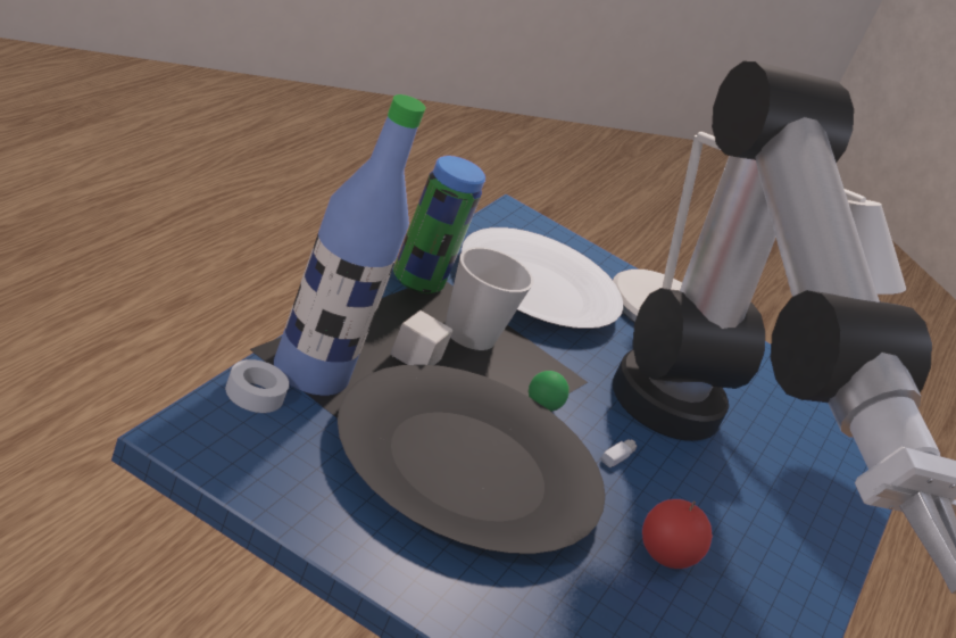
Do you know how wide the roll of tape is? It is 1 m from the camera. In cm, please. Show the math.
Depth ~ 100.0 cm (given)
Endpoints: (229, 377), (285, 395)
Apparent size = sqrt((285 - 229)**2 + (395 - 377)**2) = 59 px
Focal length ~ 1410 px
Actual size = depth * apparent size / focal length = 100.0 * 59 / 1410 = 4.2 cm
